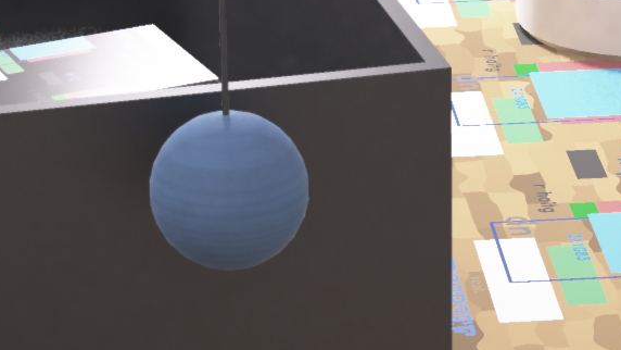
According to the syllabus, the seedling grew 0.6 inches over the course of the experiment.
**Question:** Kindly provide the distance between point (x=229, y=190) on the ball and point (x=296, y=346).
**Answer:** 3.8 inches

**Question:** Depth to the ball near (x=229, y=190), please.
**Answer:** 29.1 inches

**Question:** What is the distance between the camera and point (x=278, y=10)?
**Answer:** 39.6 inches

